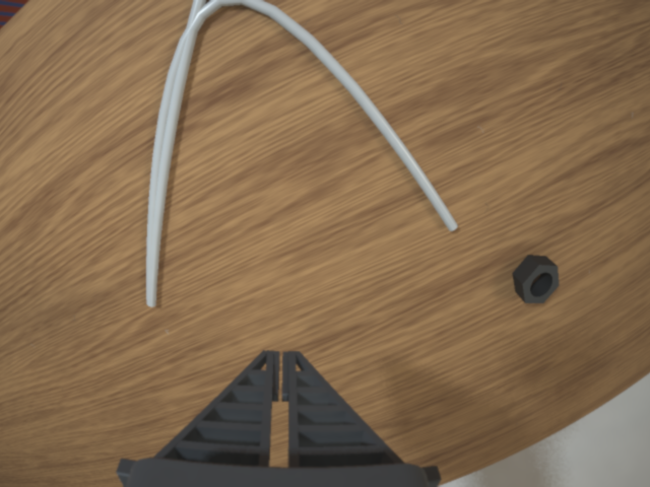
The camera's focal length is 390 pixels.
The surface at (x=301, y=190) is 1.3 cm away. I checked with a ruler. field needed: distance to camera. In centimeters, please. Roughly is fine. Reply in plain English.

That 1.3 cm doesn't fit this picture. I'd estimate 23 cm.

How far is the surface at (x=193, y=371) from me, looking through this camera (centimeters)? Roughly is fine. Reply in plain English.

Approximately 28 cm.

